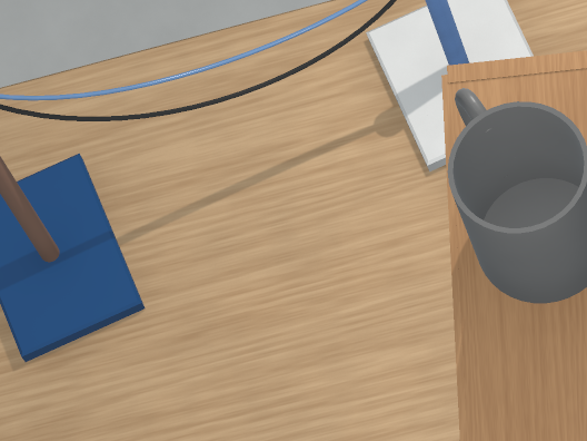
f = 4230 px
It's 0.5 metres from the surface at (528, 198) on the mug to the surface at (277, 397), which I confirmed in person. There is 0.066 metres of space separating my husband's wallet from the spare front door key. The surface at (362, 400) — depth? Depth: 2.9 metres.
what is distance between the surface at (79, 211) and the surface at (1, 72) Straight line: 0.8 metres.
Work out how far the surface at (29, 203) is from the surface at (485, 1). 0.4 metres
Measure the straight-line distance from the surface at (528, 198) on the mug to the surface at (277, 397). 0.5 metres, going by the figure you gave.
